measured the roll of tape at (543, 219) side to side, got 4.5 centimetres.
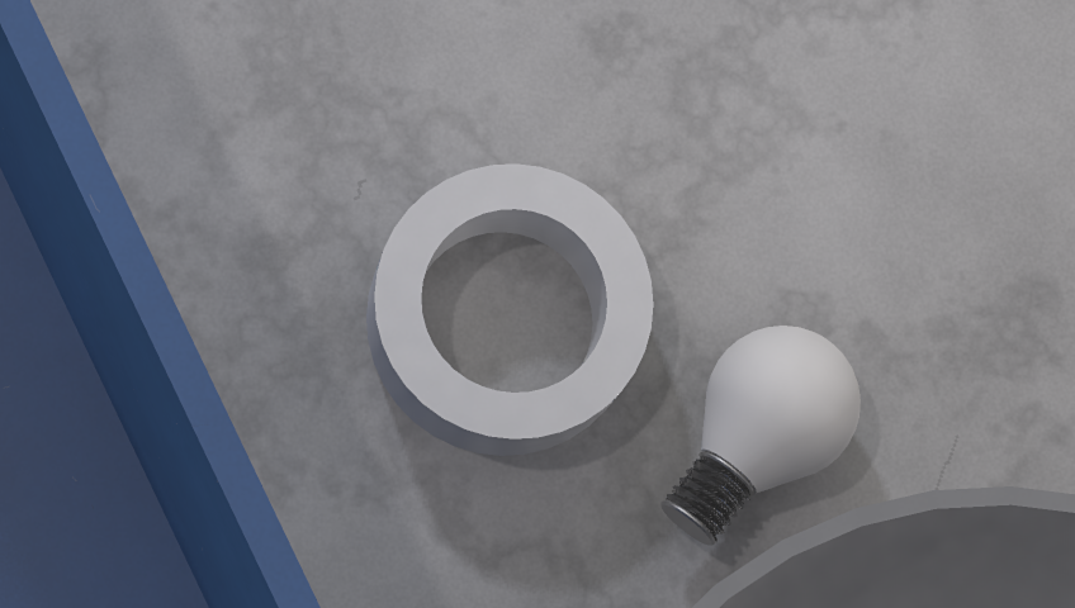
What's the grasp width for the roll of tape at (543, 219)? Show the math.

Actual span = 4.5 cm (your figure)
So the width is 4.5 cm.
